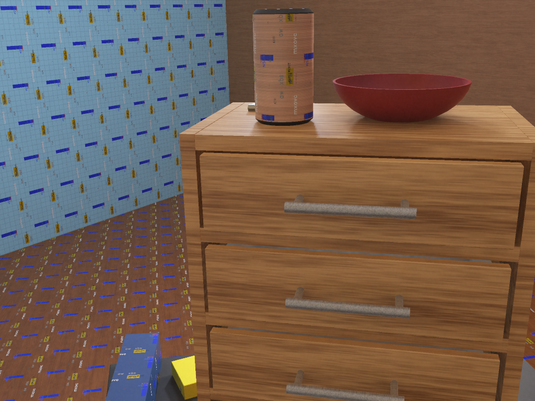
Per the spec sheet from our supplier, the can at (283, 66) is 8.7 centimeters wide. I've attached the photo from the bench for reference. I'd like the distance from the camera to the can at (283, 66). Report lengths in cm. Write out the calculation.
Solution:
True span ≈ 8.7 cm (from the question)
Endpoints: (254, 67), (313, 66)
Apparent span = √((313 − 254)² + (67 − 66)²) = 59 px
Focal length ≈ 580 px
Distance = focal length × true span / apparent span = 580 × 8.7 / 59 = 85.5 cm
